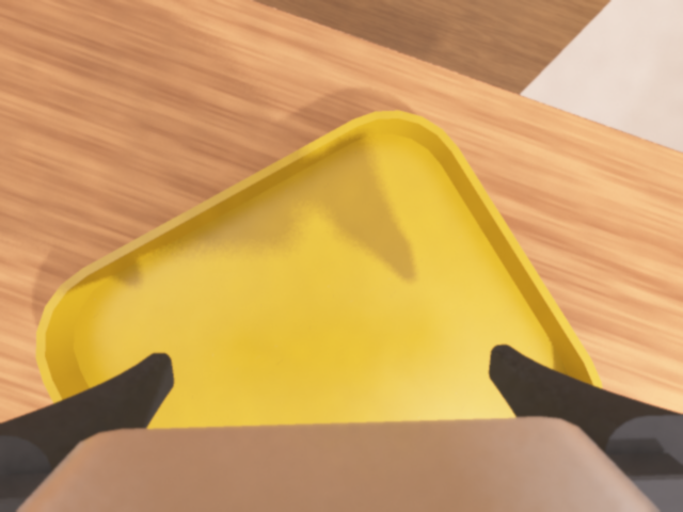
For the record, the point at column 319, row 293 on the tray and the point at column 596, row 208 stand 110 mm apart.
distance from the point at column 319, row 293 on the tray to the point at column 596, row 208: 110 mm
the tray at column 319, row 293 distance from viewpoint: 122 mm
